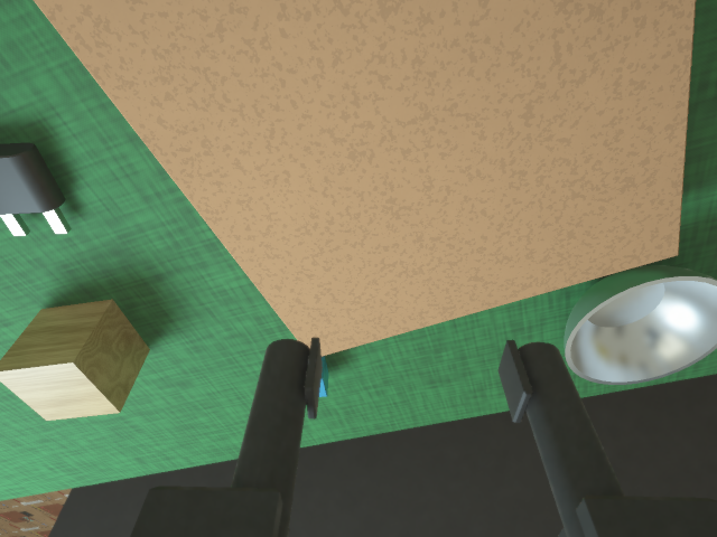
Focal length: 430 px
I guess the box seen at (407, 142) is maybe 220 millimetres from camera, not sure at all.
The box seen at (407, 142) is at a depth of 165 millimetres.
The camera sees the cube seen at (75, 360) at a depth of 228 millimetres.
